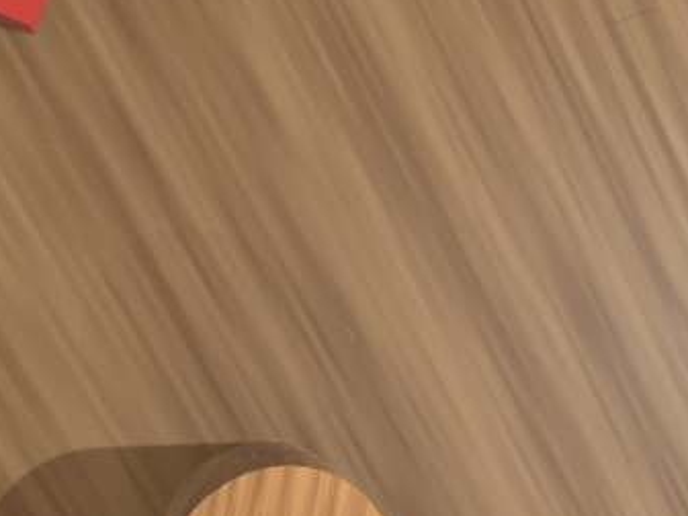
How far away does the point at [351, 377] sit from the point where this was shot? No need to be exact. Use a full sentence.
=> Relative to the camera, the point at [351, 377] sits at a depth of 18 cm.
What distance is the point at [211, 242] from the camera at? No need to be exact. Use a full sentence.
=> Along the camera's viewing axis, the point at [211, 242] is 17 cm out.
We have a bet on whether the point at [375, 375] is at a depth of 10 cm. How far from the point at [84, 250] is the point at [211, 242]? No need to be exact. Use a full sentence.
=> Between the point at [211, 242] and the point at [84, 250], the distance is 2 cm.
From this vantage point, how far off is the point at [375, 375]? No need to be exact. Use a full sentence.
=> Seen from the camera, the point at [375, 375] lies at a depth of 18 cm.
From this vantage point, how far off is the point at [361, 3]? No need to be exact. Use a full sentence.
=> Along the camera's viewing axis, the point at [361, 3] is 18 cm out.
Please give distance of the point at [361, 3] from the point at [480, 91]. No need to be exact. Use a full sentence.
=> The direct distance between the point at [361, 3] and the point at [480, 91] works out to 3 cm.
